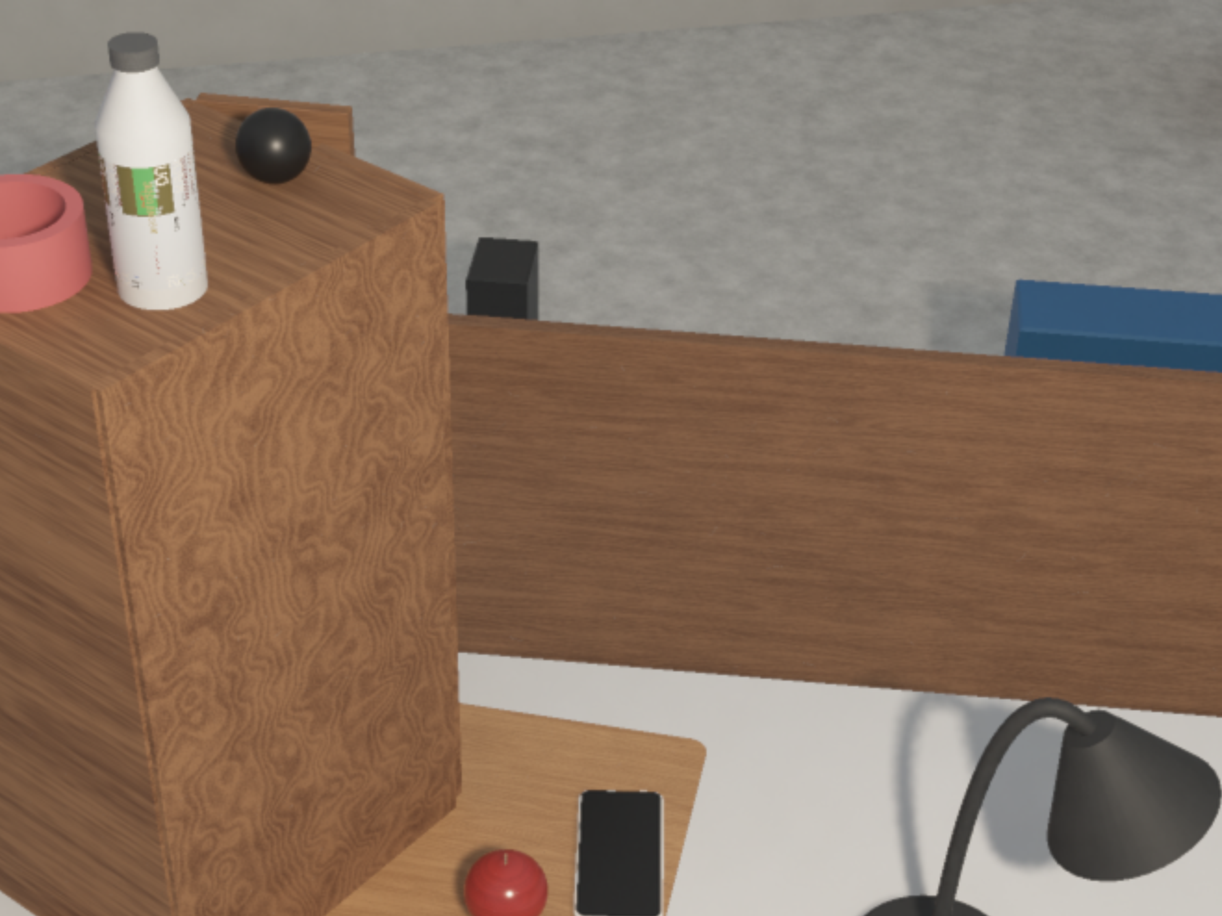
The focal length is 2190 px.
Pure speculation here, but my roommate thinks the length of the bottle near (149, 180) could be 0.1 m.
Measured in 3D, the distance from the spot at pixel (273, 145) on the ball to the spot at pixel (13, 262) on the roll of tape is 0.22 m.
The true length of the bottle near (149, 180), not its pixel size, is 0.18 m.
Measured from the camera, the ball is 1.52 m away.
